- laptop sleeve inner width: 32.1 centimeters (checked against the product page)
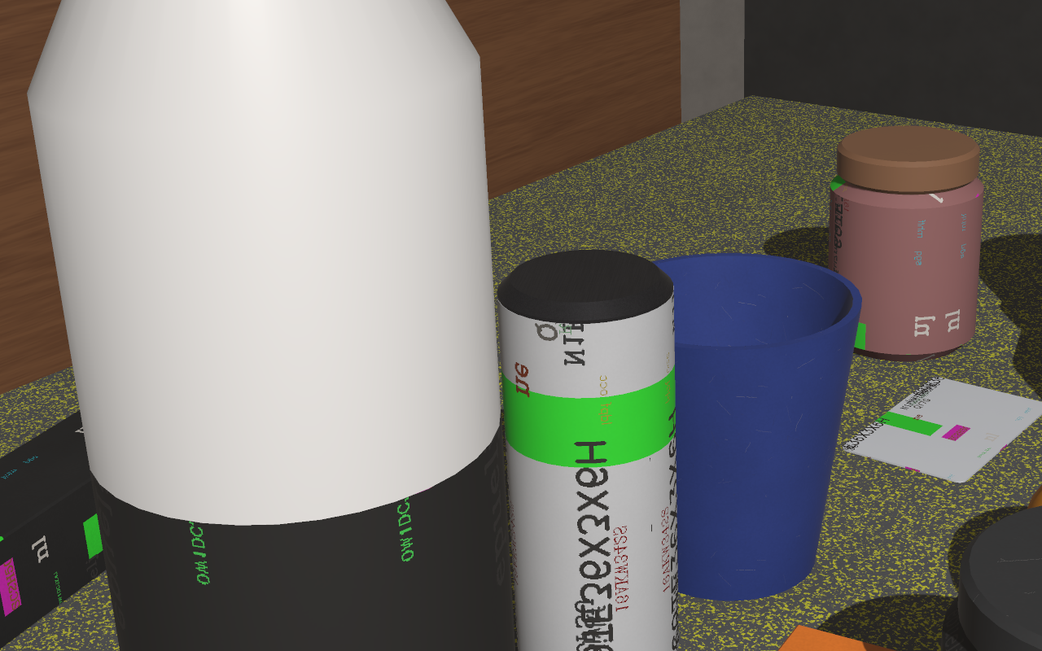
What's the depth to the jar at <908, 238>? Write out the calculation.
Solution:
Actual size ≈ 6.6 cm
Edge pixels: (829, 239), (979, 247)
Apparent size = √((979 − 829)² + (247 − 239)²) = 150 px
Focal length ≈ 1620 px
Distance = focal length × actual size ÷ apparent size = 1620 × 6.6 ÷ 150 = 71.3 cm
